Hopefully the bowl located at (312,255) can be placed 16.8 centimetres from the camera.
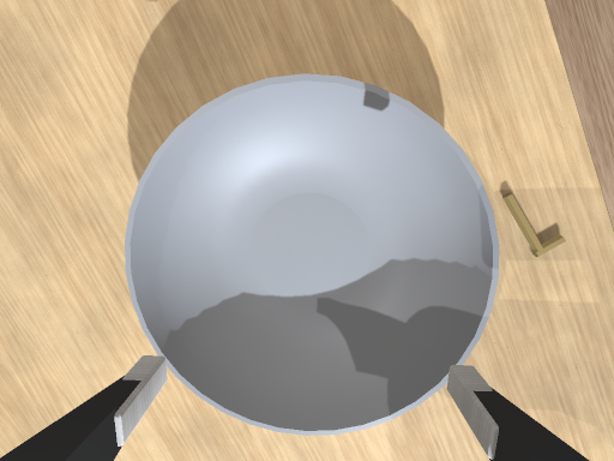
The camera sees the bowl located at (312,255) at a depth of 19.8 centimetres.
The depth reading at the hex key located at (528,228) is 18.5 centimetres.
